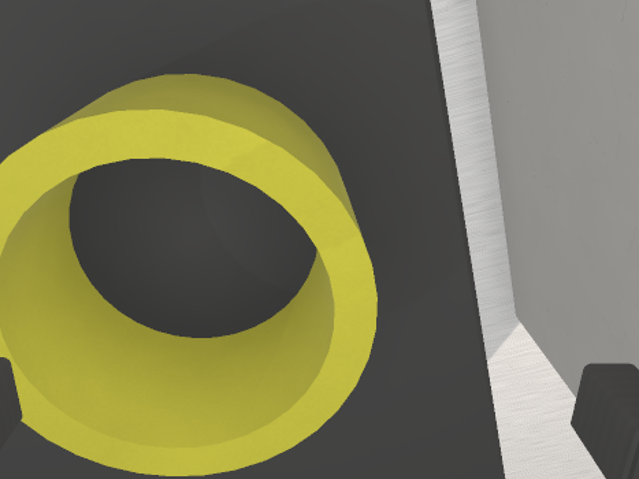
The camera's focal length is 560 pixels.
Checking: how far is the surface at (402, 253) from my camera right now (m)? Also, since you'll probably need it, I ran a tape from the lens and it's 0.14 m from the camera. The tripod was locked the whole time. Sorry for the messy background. 0.14 m
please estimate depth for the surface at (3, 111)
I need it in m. 0.12 m
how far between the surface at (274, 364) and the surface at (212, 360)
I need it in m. 0.02 m
